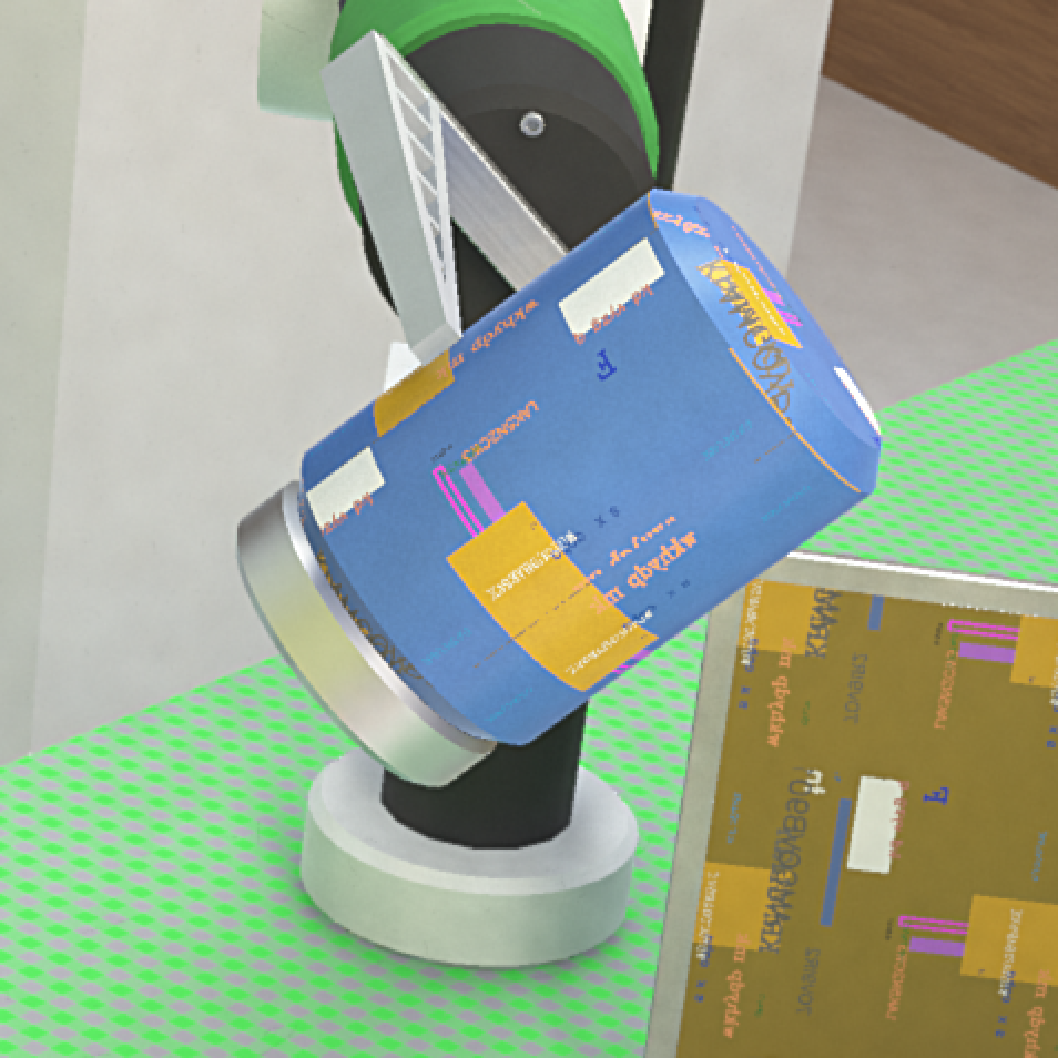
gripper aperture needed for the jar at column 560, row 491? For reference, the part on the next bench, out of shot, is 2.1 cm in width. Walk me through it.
Distance from the camera ≈ 70.2 cm
Edges: (445, 351), (665, 643)
Size in pixels = √((665 - 445)² + (643 - 351)²) = 366 px
Focal length ≈ 3810 px
Real size = distance from the camera · size in pixels / focal length = 70.2 · 366 / 3810 = 6.7 cm
